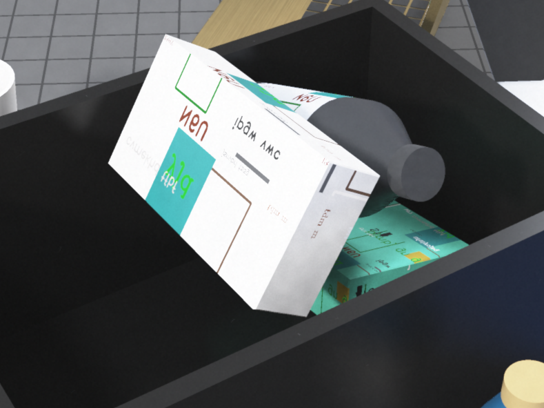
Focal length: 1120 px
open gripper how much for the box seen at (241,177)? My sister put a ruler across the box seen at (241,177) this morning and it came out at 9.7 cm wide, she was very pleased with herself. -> 9.7 cm
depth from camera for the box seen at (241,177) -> roughly 61.9 cm
